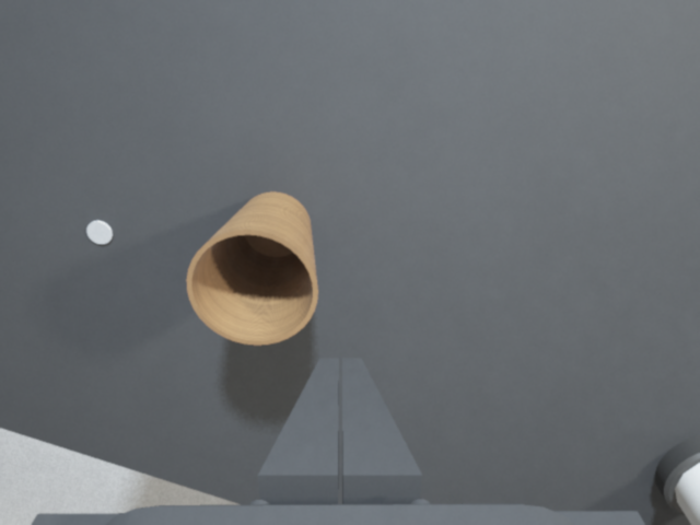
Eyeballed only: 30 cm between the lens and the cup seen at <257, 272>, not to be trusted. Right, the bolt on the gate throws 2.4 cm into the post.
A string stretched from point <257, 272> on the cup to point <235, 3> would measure 18 cm.
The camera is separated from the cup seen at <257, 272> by 39 cm.
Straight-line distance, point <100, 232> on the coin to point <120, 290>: 5 cm.
